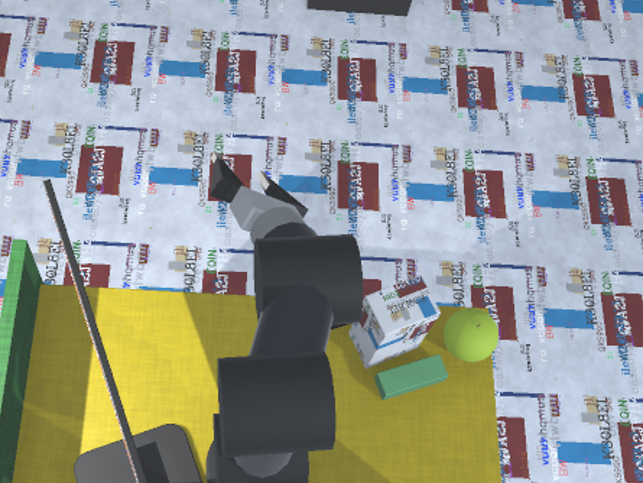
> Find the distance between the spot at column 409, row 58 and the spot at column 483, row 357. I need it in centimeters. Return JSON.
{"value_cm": 152.2}
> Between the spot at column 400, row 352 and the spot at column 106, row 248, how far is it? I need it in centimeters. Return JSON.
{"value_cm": 117.7}
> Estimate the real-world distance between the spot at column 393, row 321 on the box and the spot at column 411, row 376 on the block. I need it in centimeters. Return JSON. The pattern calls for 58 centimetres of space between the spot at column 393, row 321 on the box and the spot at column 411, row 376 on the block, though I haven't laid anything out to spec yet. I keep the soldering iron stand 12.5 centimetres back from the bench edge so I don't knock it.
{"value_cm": 14.5}
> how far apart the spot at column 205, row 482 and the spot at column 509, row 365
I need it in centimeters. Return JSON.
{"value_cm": 123.7}
